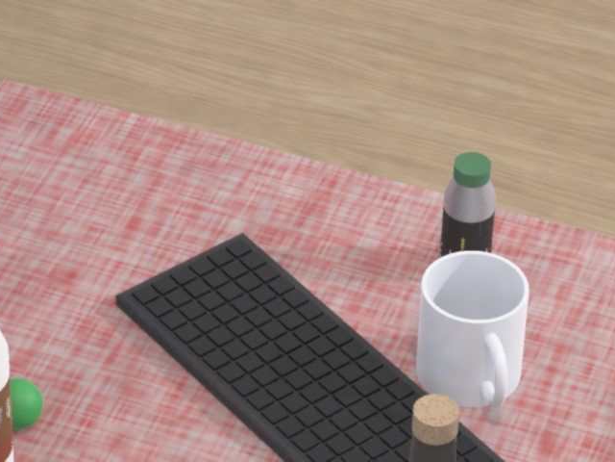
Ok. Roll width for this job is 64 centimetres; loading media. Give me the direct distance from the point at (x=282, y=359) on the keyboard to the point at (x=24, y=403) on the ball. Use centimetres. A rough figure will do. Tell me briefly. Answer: That's roughly 21 centimetres.
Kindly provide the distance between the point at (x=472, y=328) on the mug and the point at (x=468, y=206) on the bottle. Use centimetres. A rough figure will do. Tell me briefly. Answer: 15 centimetres or so.
